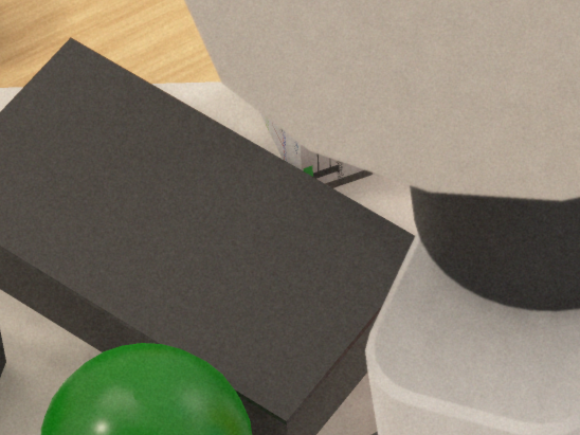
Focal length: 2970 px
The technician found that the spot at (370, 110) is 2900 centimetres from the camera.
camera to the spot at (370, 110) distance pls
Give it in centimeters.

2900 centimetres can't be right. It looks like about 51 centimetres.

